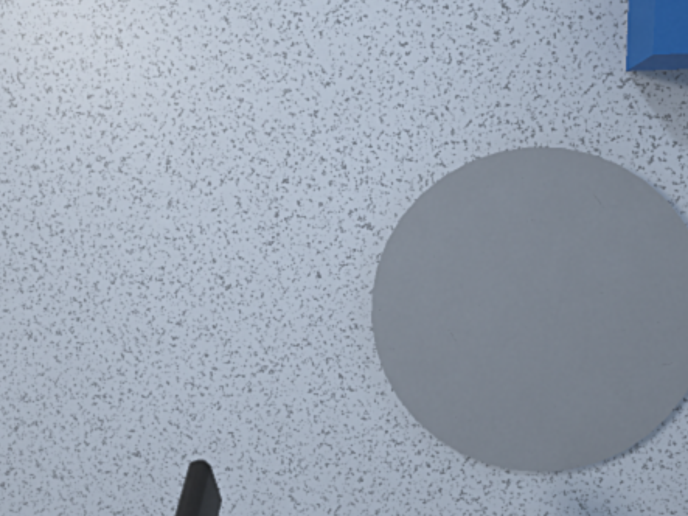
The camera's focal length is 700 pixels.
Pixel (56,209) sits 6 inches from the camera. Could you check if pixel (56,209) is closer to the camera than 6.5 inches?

yes

